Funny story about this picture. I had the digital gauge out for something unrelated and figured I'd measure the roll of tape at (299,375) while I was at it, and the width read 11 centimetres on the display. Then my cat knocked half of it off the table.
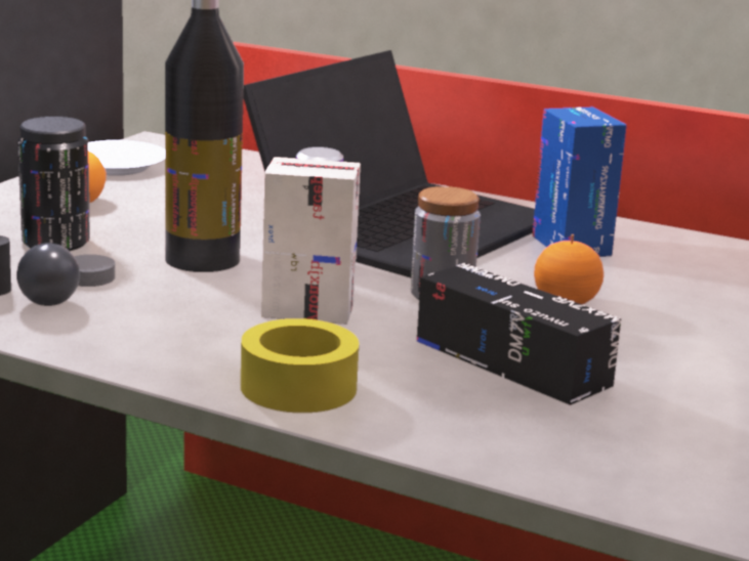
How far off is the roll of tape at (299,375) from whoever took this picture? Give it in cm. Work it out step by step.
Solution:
Physical size = 11.0 cm (your figure)
Edges: (241, 364), (357, 367)
Apparent size = sqrt((357 - 241)**2 + (367 - 364)**2) = 116 px
Focal length ~ 1460 px
Depth = focal length * physical size / apparent size = 1460 * 11.0 / 116 = 138.4 cm
